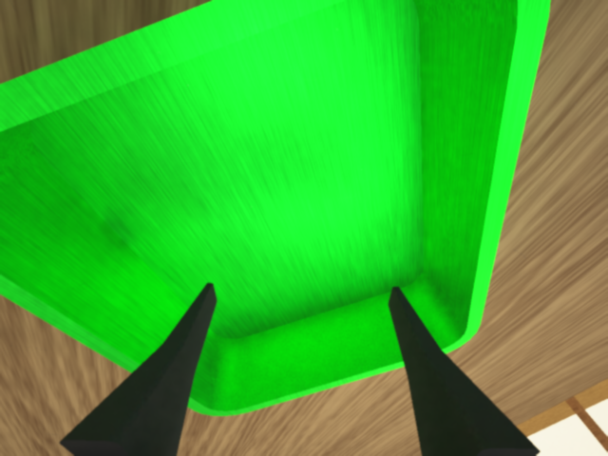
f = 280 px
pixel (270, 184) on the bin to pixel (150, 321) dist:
0.099 m
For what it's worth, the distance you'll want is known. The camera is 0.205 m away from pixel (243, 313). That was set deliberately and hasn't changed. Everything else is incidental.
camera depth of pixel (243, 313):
0.205 m
